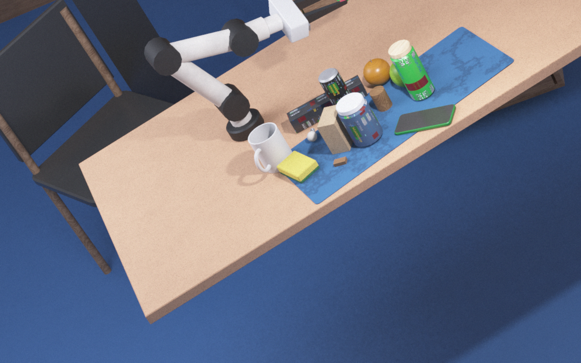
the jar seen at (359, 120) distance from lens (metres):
4.3
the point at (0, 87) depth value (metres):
5.66
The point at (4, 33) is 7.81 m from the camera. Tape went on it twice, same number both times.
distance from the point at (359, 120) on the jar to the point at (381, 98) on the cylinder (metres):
0.14
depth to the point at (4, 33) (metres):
7.81
